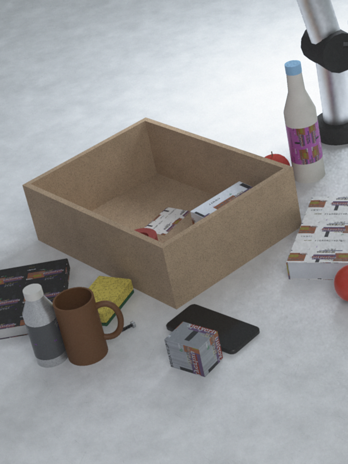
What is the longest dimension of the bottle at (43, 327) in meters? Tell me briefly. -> My estimate is 0.14 m.
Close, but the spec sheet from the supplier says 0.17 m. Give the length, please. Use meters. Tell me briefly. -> It's 0.17 m long.
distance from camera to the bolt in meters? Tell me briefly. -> That's 2.38 m.
